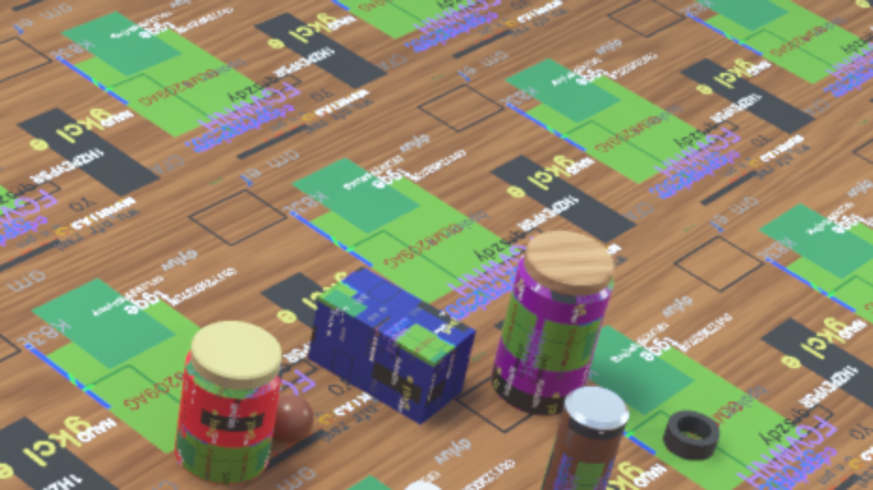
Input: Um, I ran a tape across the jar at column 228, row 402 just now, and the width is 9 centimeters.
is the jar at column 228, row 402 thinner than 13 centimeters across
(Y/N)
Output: Y.
